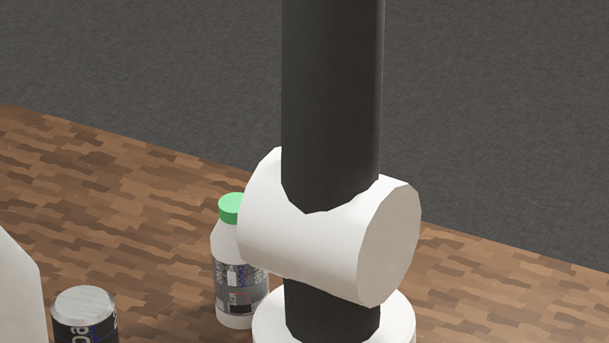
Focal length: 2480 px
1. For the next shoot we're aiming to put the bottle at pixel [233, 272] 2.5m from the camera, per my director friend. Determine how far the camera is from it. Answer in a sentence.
It's roughly 2.17m from the lens.
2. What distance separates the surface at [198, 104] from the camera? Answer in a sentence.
I'd estimate 3.96m.
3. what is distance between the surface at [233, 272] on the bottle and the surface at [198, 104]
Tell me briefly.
About 1.8m, straight-line.
